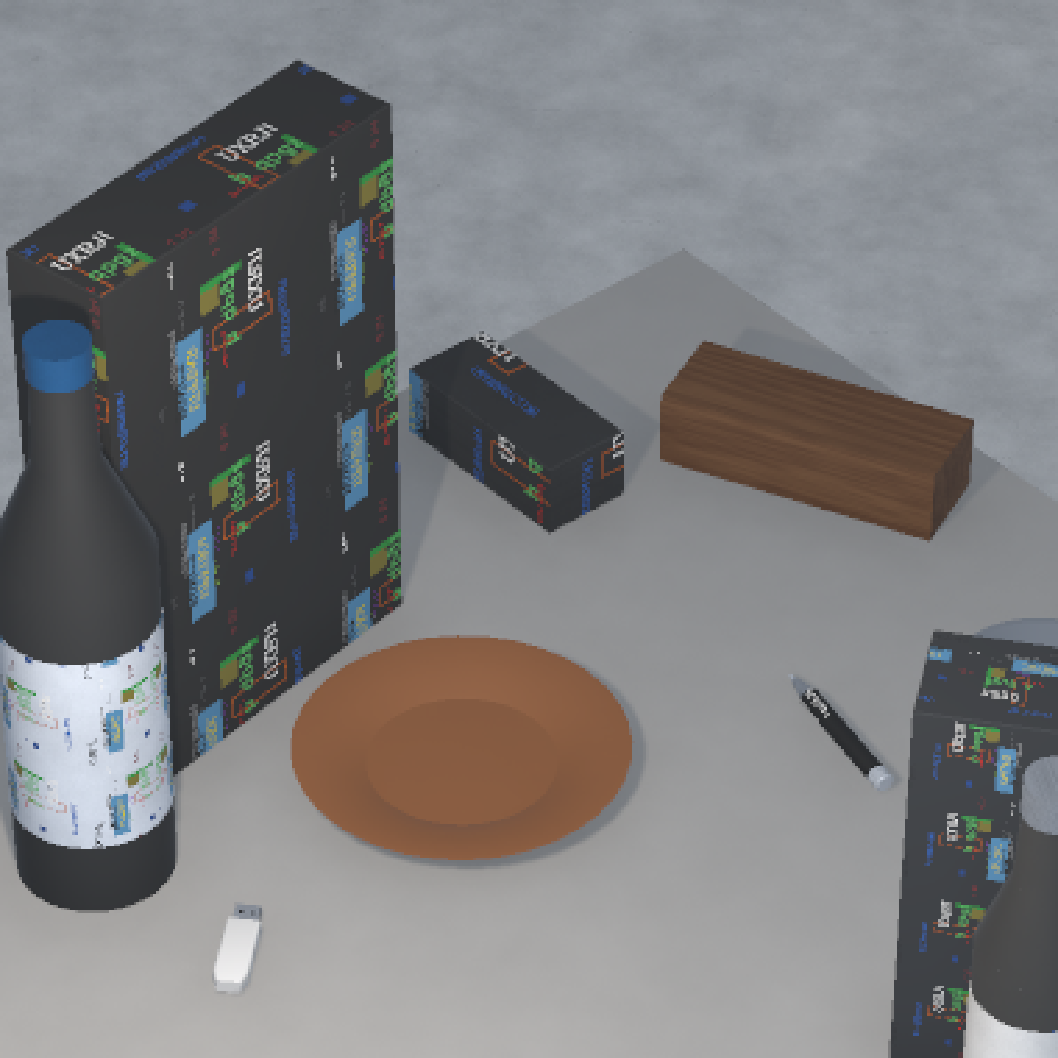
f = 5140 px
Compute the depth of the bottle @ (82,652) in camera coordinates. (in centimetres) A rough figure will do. 229 centimeters
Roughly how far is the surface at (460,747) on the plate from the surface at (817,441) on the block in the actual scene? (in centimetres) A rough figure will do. 26 centimeters
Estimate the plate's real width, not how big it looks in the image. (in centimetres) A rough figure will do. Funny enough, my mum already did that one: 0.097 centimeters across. I think there's been a mix-up: it looks like 16 centimeters, not 0.097 centimeters.
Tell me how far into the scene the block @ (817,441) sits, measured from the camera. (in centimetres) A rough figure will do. 259 centimeters
